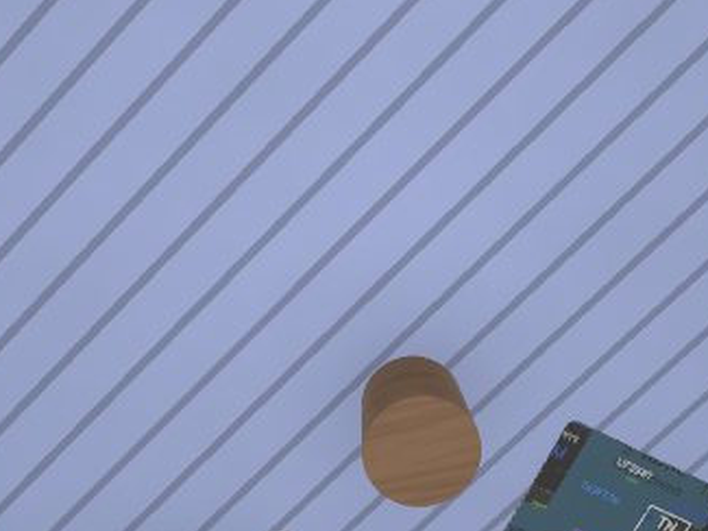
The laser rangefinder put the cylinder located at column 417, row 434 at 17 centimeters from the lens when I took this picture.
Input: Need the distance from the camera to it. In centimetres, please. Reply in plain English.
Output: Depth: 17 cm.
